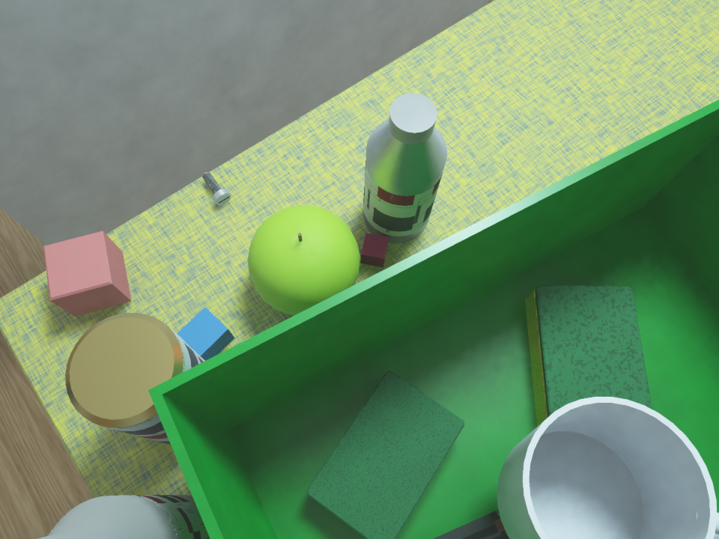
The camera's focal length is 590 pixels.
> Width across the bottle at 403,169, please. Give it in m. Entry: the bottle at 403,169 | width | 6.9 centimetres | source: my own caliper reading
0.069 metres
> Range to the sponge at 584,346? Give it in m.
0.546 metres
